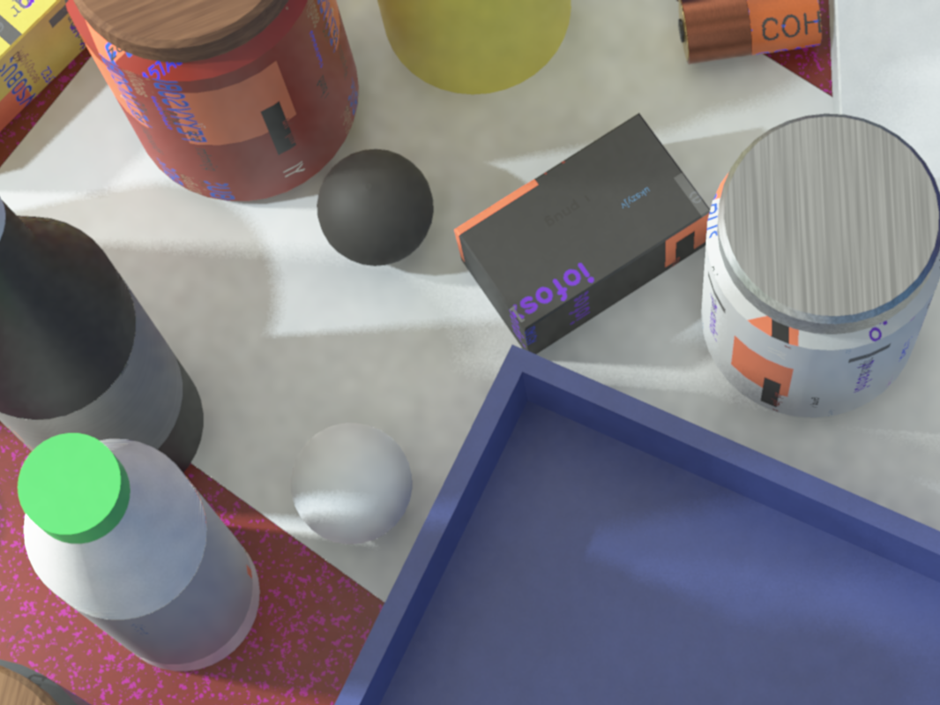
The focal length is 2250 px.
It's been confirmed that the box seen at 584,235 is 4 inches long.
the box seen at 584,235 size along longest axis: 4 inches
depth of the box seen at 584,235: 39 inches
